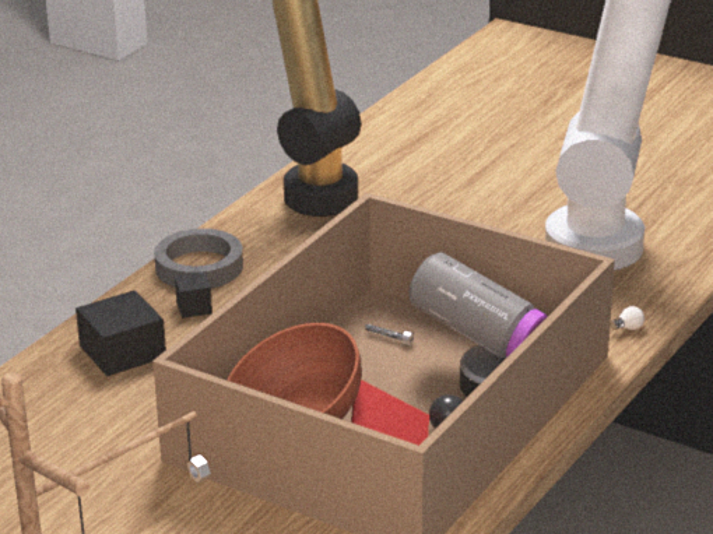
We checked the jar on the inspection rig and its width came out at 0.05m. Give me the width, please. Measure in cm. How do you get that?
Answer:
Real size = 5.0 cm (your figure)
Answer: 5.0 cm
